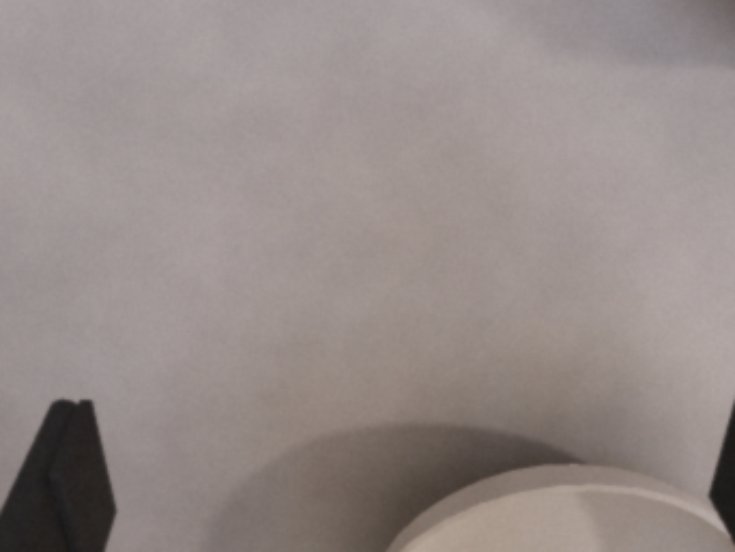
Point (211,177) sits 26.8 cm from the camera.
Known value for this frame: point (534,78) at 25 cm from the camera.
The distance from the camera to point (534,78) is 25 cm.
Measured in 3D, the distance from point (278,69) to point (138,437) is 15.5 cm.
